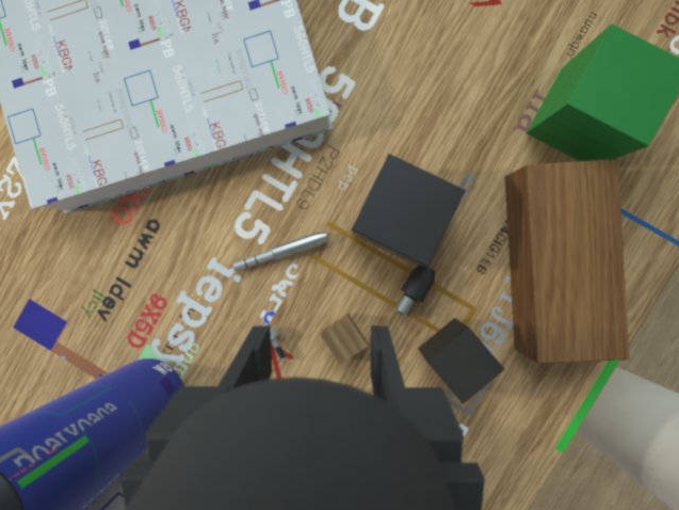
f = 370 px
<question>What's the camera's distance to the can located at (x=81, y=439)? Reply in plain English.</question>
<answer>The scene depth at the can located at (x=81, y=439) is 168 millimeters.</answer>
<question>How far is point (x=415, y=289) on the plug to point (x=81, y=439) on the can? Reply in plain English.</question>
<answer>The direct distance between point (x=415, y=289) on the plug and point (x=81, y=439) on the can works out to 191 millimeters.</answer>
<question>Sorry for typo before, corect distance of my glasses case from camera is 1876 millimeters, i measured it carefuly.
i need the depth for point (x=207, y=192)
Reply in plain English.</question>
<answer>The depth of point (x=207, y=192) is 262 millimeters.</answer>
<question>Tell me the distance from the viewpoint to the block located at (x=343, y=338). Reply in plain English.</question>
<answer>The distance from the camera to the block located at (x=343, y=338) is 241 millimeters.</answer>
